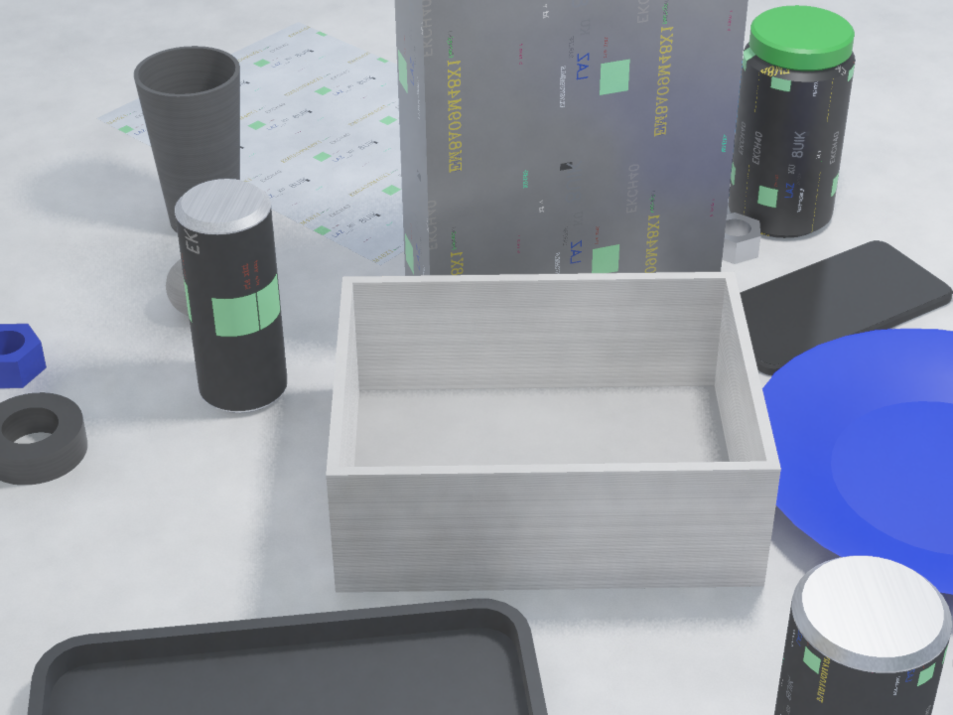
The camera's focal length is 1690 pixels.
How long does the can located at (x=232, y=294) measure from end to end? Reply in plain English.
The longest visible dimension of the can located at (x=232, y=294) is 14 centimeters.
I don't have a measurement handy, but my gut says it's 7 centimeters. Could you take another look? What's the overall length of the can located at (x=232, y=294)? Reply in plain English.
The overall length of the can located at (x=232, y=294) works out to 14 centimeters.
